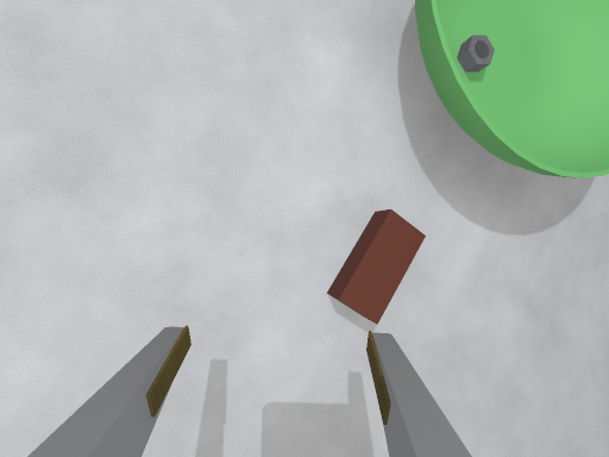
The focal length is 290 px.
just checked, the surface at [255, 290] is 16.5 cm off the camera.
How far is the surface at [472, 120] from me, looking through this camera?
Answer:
15.4 cm
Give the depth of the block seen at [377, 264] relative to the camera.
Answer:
16.6 cm
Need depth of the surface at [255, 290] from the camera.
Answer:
16.5 cm
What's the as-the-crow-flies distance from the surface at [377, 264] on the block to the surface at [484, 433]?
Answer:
15.6 cm
